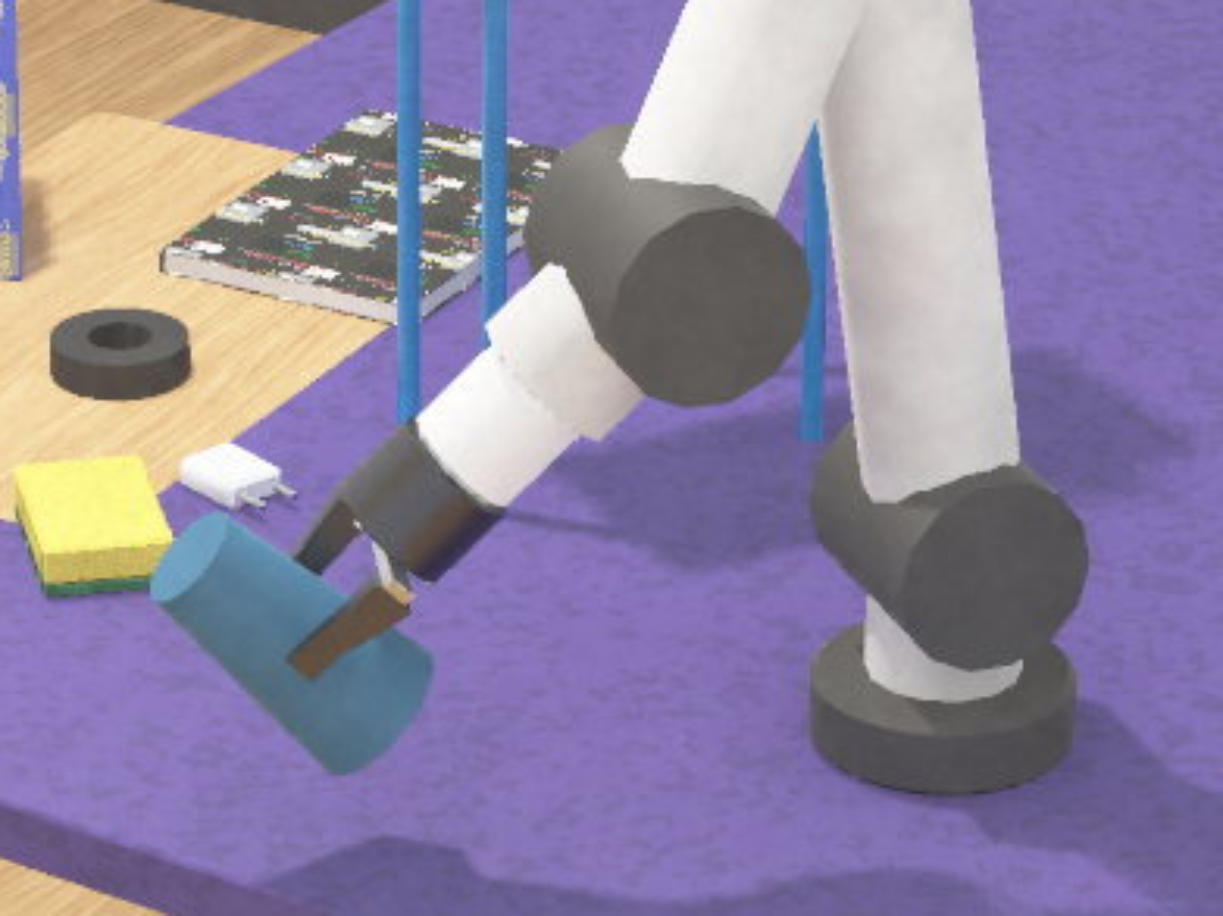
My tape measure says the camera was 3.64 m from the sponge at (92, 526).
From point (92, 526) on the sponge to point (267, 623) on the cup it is 0.37 m.
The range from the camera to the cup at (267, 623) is 3.28 m.
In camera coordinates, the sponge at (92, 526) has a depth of 3.64 m.
